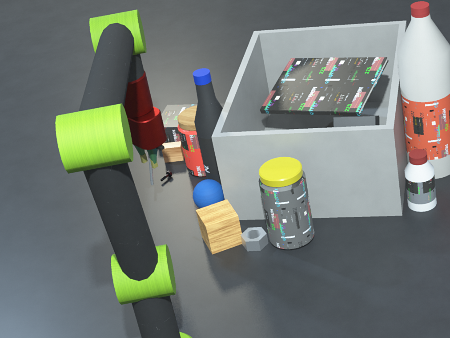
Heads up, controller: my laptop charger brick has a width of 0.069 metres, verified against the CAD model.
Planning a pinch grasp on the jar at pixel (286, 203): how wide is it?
It's about 0.07 metres across.

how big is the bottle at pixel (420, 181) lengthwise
It's 0.11 metres long.

